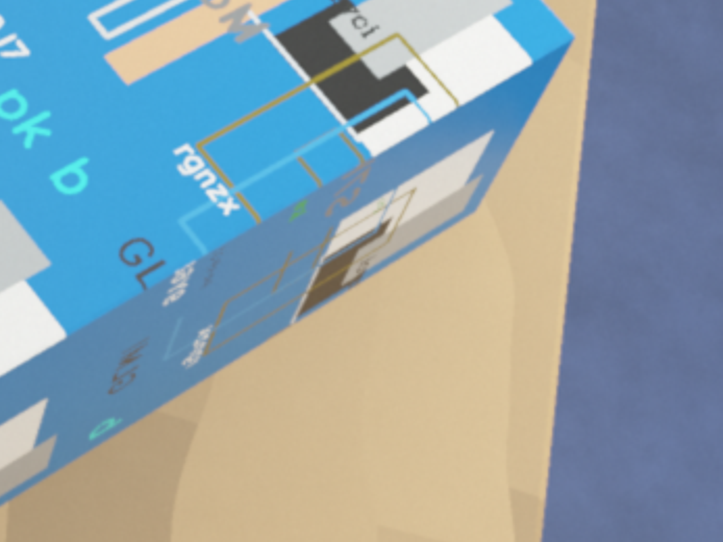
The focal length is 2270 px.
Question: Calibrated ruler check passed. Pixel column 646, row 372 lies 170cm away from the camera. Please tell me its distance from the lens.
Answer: 170cm.

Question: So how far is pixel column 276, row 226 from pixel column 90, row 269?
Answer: Roughly 4.3cm.

